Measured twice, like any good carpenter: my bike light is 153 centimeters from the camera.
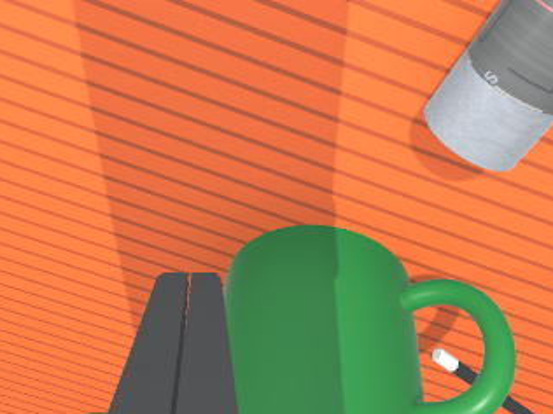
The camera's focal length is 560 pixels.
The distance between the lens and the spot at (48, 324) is 31 centimeters.
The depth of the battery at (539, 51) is 15 centimeters.
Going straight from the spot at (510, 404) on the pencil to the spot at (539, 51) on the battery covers 22 centimeters.
